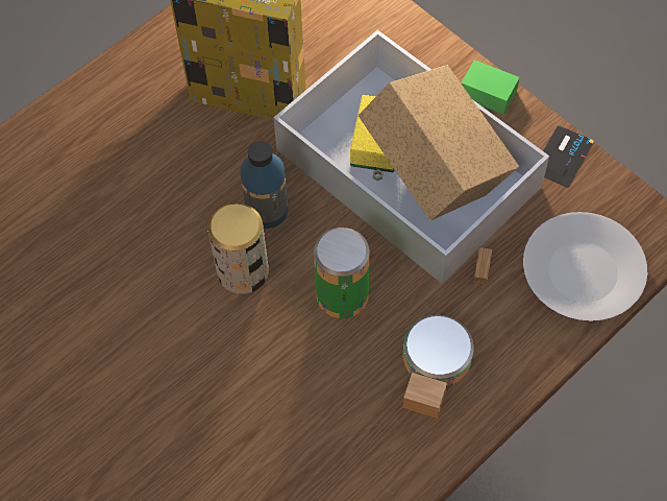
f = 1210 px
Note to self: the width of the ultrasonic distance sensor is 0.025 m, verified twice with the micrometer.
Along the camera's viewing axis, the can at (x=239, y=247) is 1.44 m out.
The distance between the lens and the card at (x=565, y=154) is 1.64 m.
